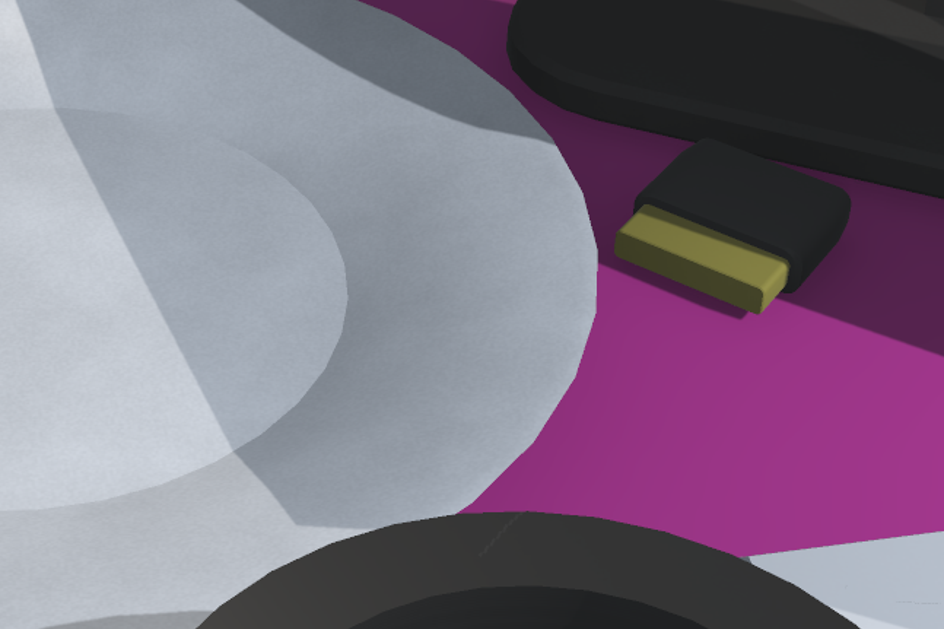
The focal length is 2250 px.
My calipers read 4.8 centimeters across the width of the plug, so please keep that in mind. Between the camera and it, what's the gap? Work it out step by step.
Physical span ~ 4.8 cm (given)
Edge pixels: (646, 187), (822, 261)
Span in the image = sqrt((822 - 646)**2 + (261 - 187)**2) = 191 px
Depth = focal length * physical span / span in the image = 2250 * 4.8 / 191 = 56.5 cm
